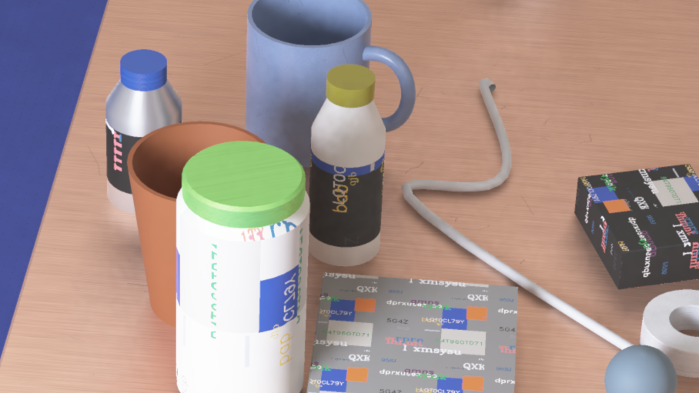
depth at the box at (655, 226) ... 1.69 metres
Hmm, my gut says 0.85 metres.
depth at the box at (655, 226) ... 1.69 metres
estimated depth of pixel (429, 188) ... 1.77 metres
